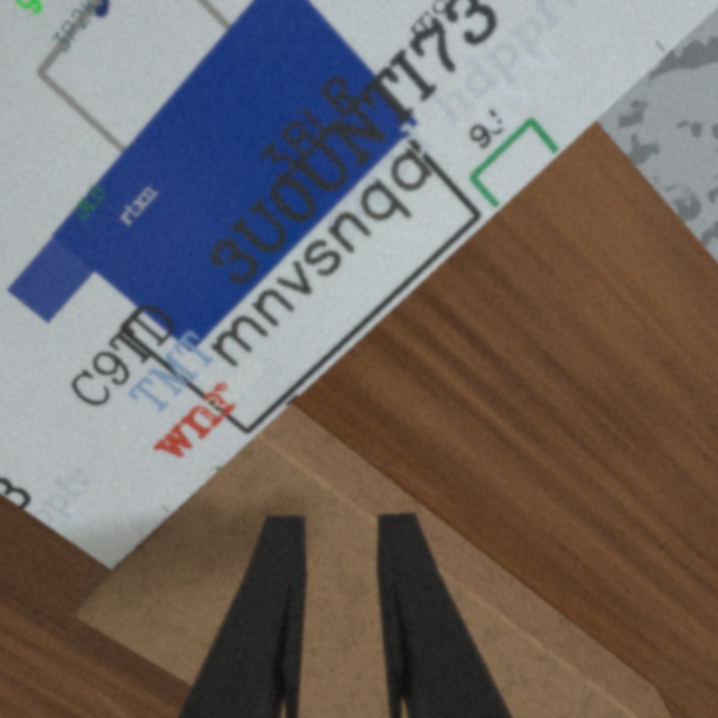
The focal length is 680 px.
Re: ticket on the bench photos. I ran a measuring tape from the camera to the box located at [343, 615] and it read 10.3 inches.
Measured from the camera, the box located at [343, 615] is 10.3 inches away.
